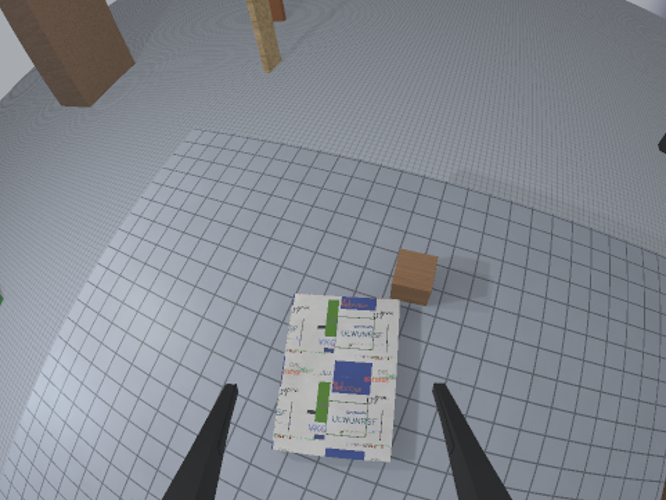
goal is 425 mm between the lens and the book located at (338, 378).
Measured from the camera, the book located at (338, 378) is 384 mm away.
